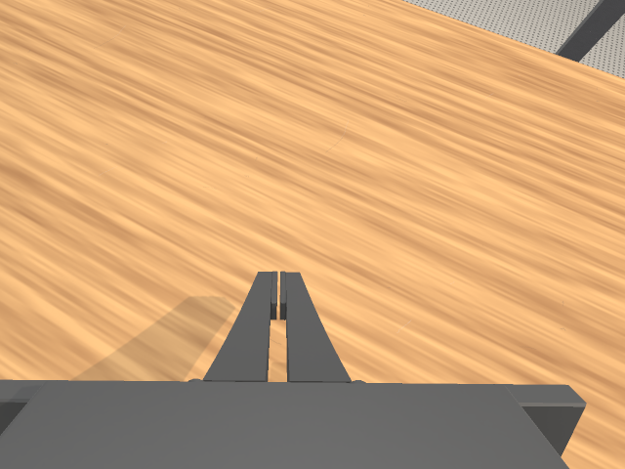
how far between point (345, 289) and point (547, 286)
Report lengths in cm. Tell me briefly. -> ~10.9 cm
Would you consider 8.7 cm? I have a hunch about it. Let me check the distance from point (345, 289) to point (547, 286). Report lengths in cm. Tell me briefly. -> 10.9 cm or so.
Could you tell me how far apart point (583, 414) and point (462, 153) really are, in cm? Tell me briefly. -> Somewhere around 14.9 cm.
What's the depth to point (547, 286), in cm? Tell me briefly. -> About 19 cm from the camera.
